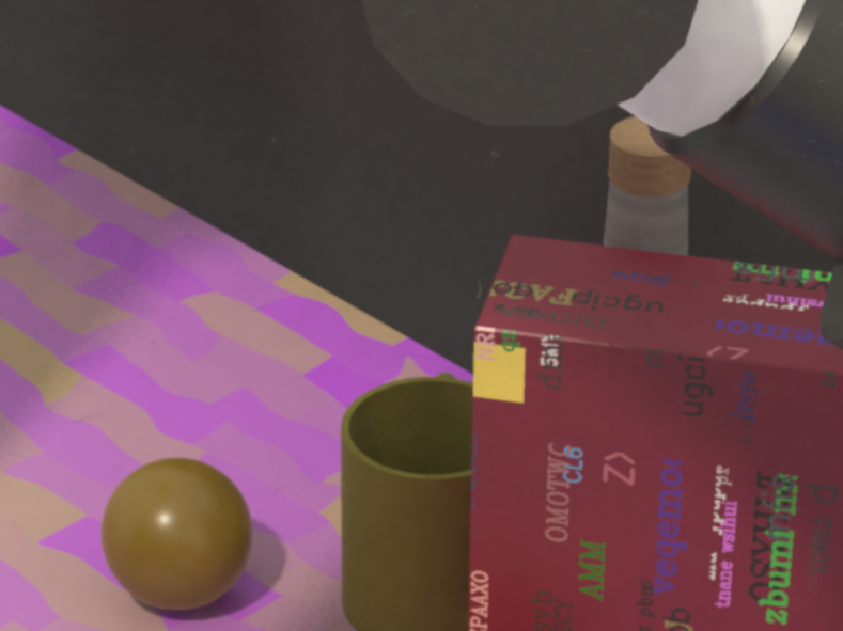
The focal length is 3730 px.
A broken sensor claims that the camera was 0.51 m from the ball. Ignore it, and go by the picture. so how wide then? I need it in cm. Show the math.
Depth: about 149.5 cm
Edge pixels: (100, 533), (252, 533)
Span in the image = 252 - 100 = 152 px
Physical span = depth * span in the image / focal length = 149.5 * 152 / 3730 = 6.1 cm
